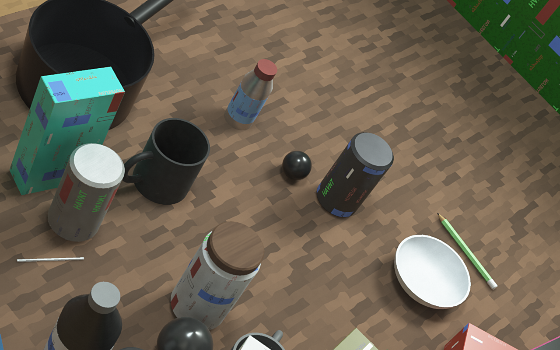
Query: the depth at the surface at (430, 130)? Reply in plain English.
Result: The surface at (430, 130) sits 1680mm from the camera.
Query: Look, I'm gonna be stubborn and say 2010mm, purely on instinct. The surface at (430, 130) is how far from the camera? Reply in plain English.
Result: The camera sees the surface at (430, 130) at a depth of 1680mm.
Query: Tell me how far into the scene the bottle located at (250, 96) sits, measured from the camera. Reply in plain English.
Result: The bottle located at (250, 96) is at a depth of 1453mm.
